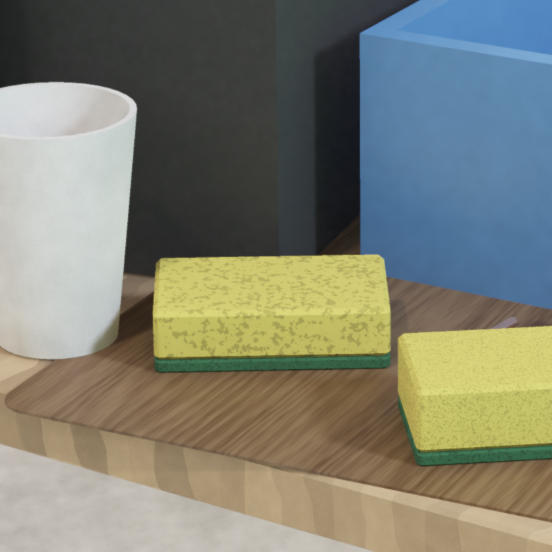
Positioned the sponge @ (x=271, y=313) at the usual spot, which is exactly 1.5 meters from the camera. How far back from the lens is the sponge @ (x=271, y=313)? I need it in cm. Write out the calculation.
Depth = 150.0 cm (your figure)
No estimate is needed, so the answer is 150.0 cm.
